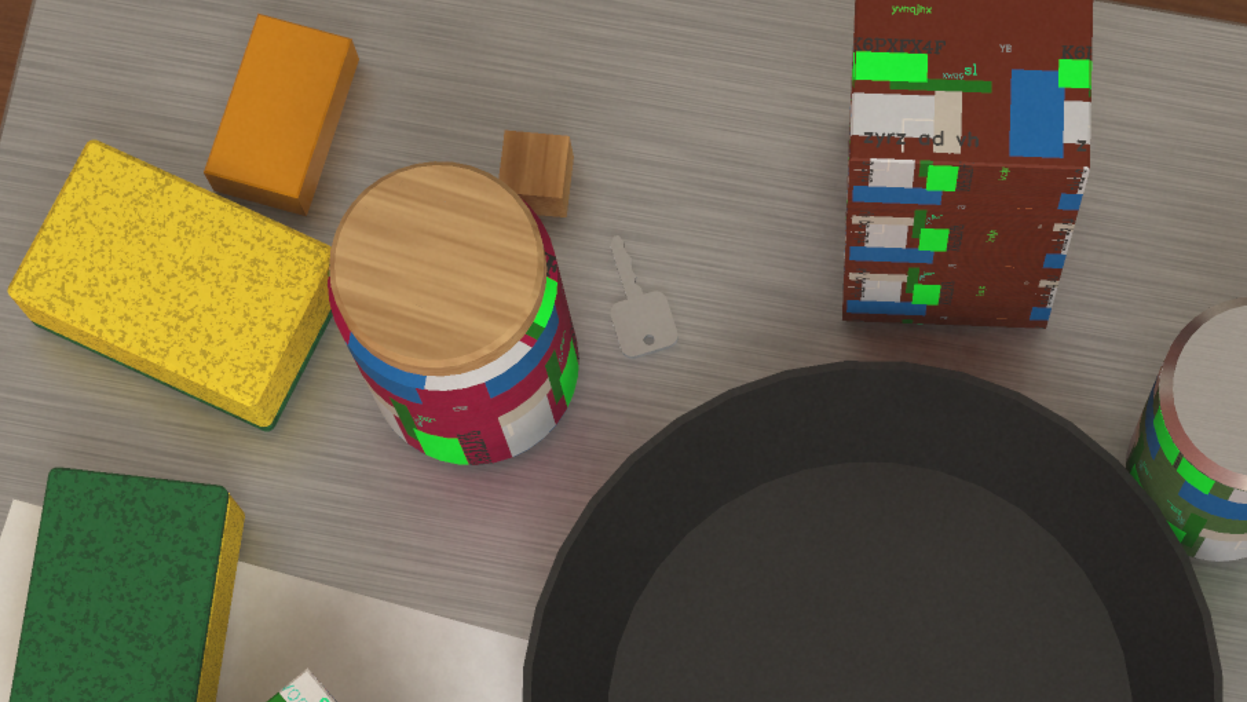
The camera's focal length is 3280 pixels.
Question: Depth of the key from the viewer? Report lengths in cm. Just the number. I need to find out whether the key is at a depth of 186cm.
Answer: 119

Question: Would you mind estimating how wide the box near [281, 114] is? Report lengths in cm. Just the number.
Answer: 4

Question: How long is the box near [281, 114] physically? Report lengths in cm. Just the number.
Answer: 7

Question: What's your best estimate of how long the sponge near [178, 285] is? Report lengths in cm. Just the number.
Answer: 10

